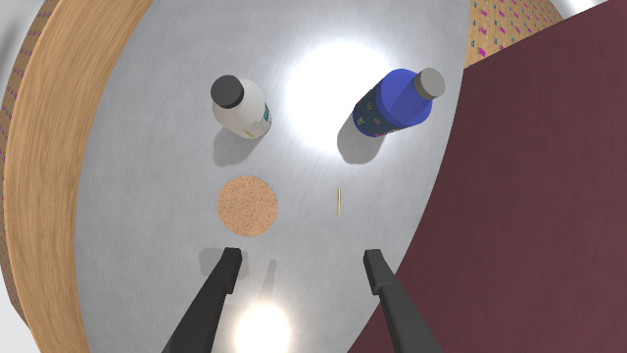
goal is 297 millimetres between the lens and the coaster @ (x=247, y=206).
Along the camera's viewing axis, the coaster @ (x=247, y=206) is 338 millimetres out.
